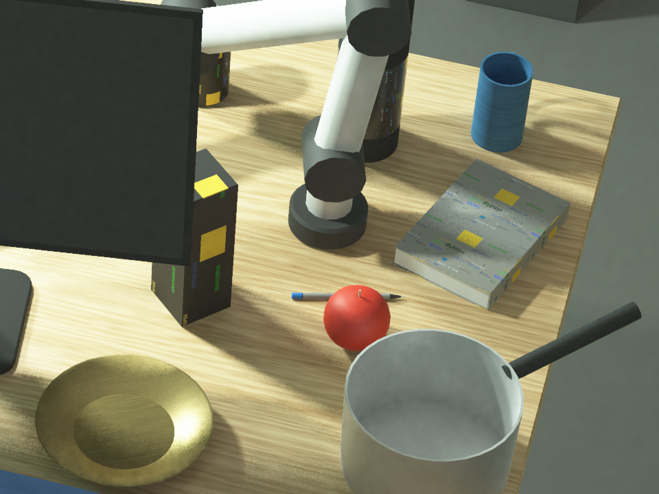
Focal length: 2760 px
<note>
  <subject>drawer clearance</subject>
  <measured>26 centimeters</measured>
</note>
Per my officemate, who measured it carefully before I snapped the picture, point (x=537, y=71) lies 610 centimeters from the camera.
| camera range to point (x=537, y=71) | 610 centimeters |
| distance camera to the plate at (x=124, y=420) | 381 centimeters |
